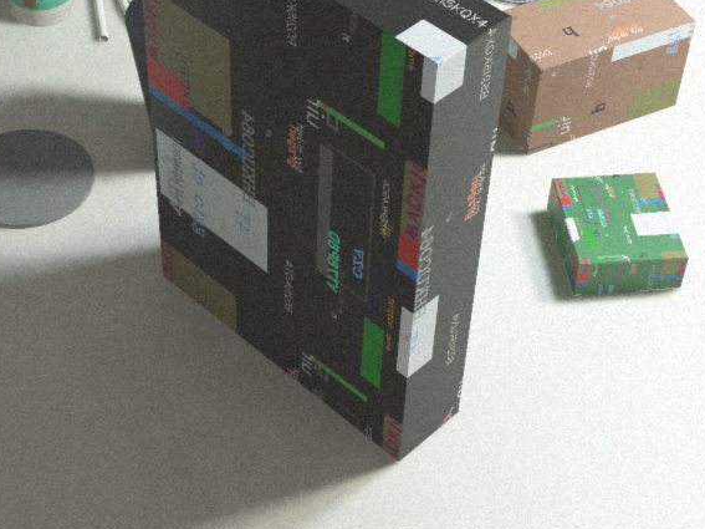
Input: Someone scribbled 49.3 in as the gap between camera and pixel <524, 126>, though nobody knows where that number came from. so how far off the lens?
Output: 42.3 in
